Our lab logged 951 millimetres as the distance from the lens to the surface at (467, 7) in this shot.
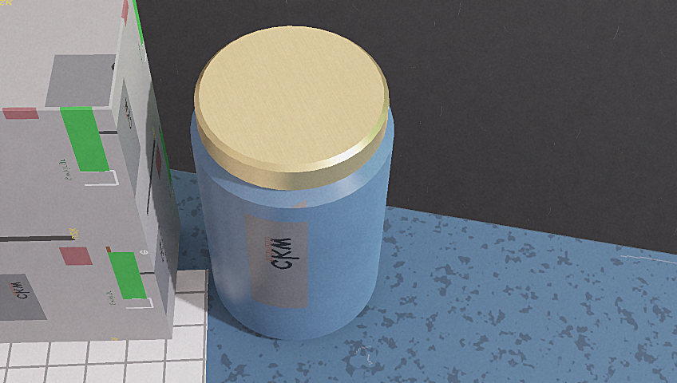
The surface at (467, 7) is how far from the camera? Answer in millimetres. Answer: Using the given value, 951 millimetres.
